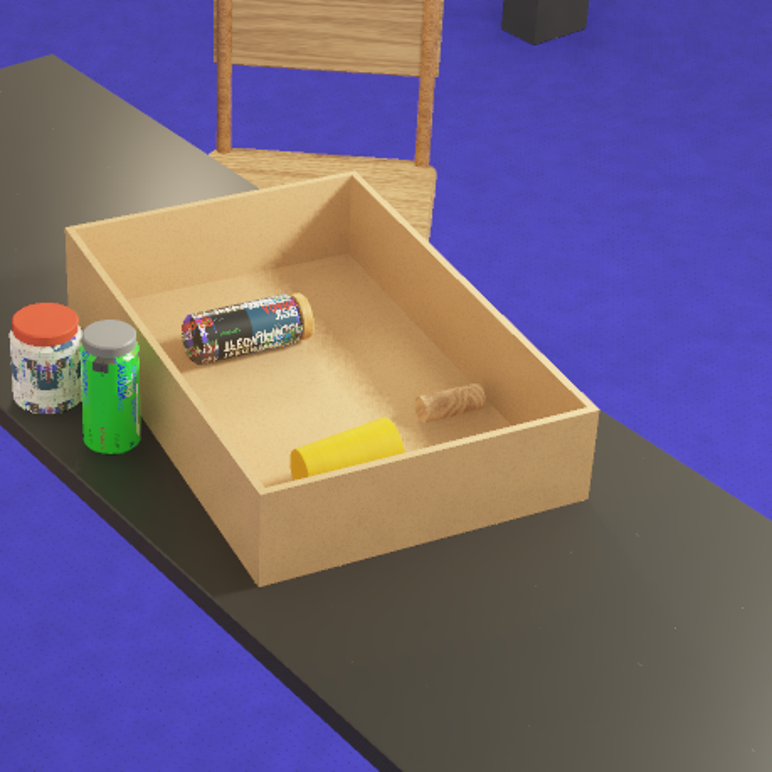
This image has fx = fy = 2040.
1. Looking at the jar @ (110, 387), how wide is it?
approx. 0.06 m
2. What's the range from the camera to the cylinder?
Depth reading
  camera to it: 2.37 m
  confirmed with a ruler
2.37 m
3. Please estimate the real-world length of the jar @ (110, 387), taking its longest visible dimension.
approx. 0.16 m
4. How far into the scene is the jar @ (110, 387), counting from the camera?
approx. 2.27 m
